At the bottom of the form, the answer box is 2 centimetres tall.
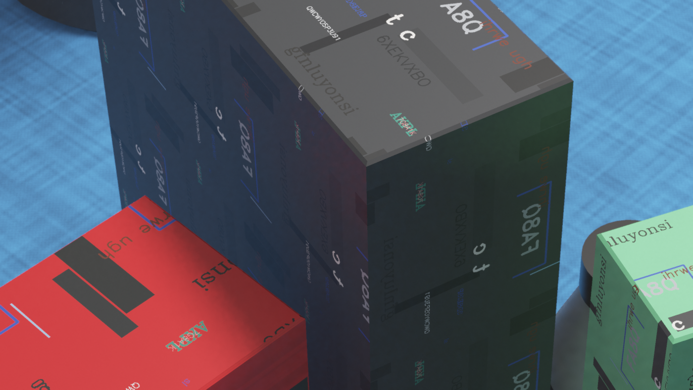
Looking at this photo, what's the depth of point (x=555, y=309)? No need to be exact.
Roughly 53 centimetres
